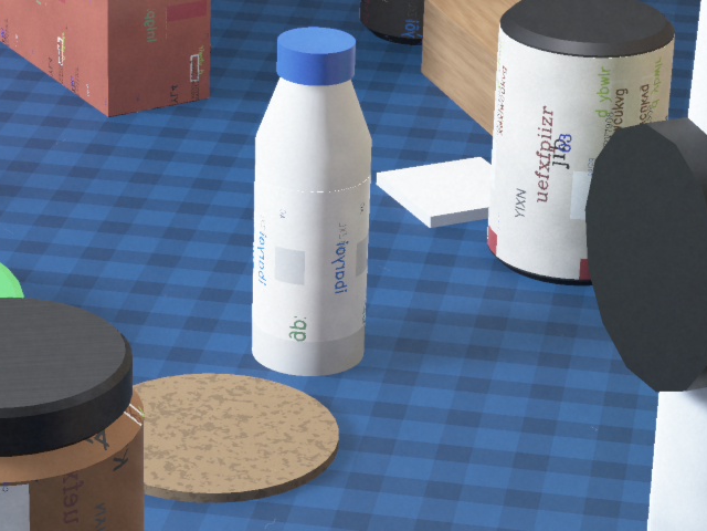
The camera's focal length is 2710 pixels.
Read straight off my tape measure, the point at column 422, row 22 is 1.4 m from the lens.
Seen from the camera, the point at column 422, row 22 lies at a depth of 1.4 m.
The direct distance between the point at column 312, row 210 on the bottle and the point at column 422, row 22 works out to 0.387 m.
